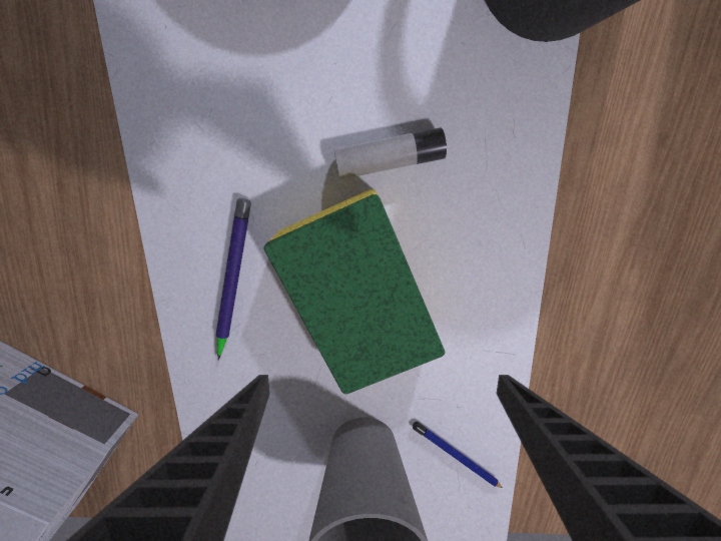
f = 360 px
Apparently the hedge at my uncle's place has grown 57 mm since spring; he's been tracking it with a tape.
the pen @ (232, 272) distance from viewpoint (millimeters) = 240
